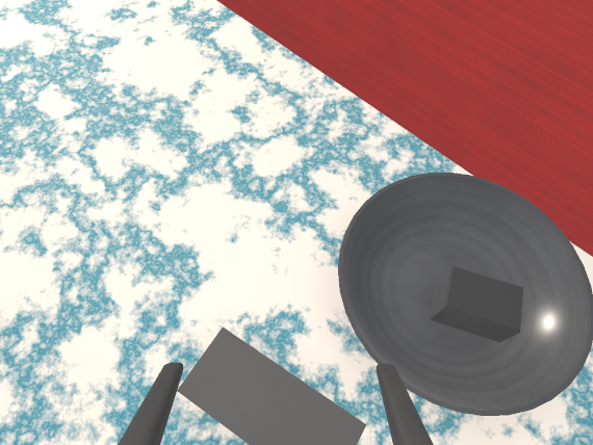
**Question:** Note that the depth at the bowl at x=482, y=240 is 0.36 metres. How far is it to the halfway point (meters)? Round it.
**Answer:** 0.18 metres

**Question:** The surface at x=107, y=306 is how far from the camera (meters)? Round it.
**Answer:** 0.33 metres

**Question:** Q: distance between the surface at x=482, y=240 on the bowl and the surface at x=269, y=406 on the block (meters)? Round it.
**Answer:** 0.22 metres

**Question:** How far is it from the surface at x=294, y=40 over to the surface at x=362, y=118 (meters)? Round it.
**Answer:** 0.24 metres

